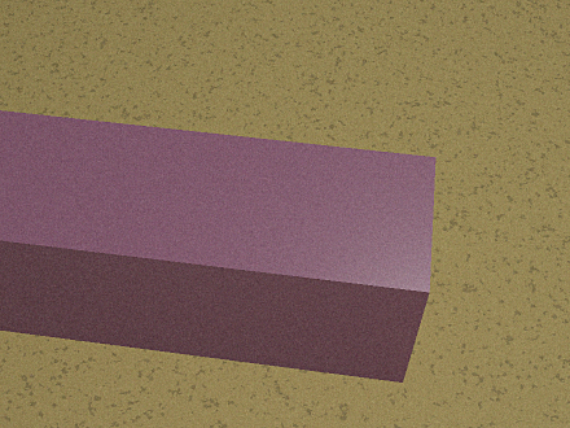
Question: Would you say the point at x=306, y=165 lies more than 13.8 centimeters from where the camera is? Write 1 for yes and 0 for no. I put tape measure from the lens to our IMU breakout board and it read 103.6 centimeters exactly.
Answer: 1.

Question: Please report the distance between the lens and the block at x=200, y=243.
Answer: 18 centimeters.

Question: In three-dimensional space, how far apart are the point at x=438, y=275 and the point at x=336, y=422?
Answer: 4.7 centimeters.

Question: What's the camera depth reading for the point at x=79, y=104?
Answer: 25.6 centimeters.

